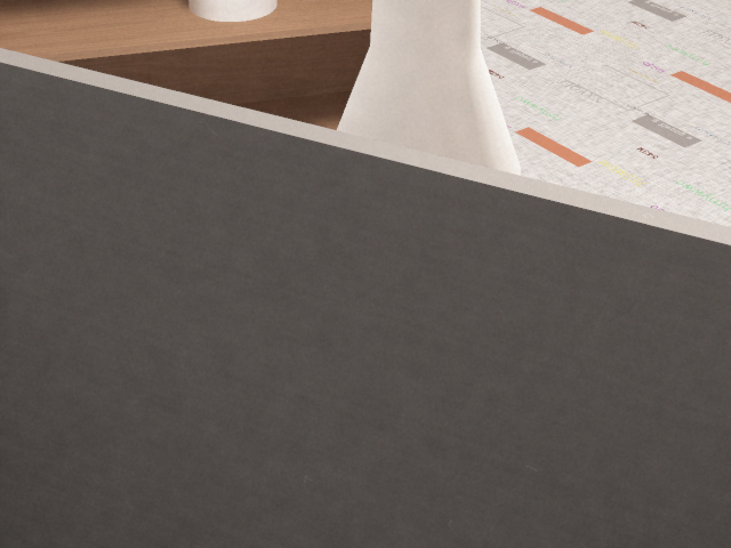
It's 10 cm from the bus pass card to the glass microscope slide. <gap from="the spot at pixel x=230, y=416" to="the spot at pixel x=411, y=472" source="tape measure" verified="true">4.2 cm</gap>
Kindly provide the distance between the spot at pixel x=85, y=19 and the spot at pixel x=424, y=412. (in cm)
Straight line: 105.7 cm.
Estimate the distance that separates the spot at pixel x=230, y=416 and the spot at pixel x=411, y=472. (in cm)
Straight line: 4.2 cm.
